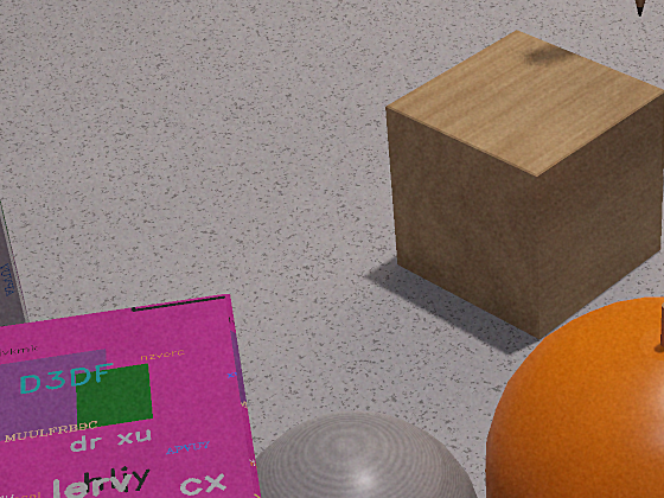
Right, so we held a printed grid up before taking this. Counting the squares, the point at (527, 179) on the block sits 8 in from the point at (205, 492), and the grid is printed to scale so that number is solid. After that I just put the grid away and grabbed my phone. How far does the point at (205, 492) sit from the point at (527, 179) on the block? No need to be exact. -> 8 in
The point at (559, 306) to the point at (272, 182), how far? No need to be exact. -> 4 in
